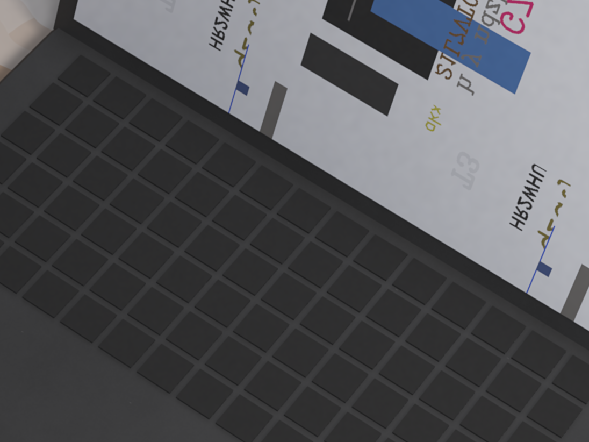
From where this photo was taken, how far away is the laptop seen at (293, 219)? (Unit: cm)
98.3 cm.
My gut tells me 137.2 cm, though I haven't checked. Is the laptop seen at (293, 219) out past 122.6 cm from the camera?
No.
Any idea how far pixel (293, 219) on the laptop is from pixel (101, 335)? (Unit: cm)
9.6 cm.
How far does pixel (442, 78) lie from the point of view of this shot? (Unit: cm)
93.5 cm.
